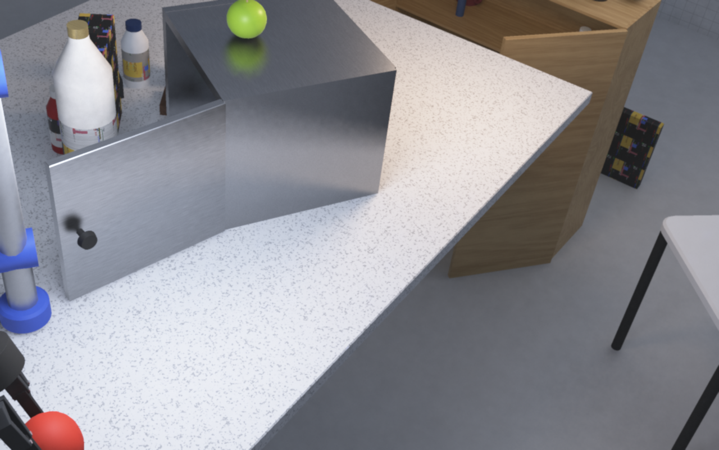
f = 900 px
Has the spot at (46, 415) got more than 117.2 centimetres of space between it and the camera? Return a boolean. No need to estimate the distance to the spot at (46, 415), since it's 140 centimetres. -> True.
